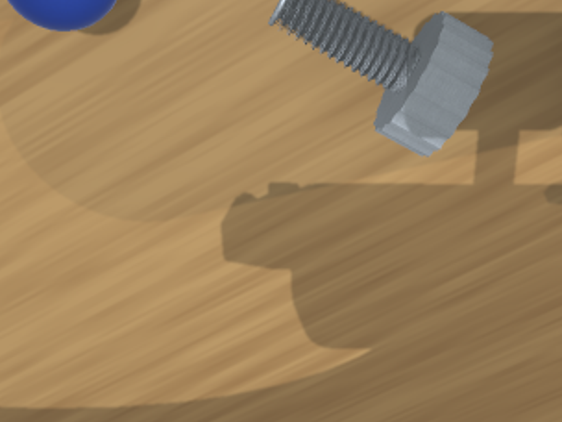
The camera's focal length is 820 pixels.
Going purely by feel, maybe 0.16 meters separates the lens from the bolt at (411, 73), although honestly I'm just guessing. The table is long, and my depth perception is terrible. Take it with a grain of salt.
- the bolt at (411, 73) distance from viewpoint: 0.271 meters
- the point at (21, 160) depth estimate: 0.344 meters
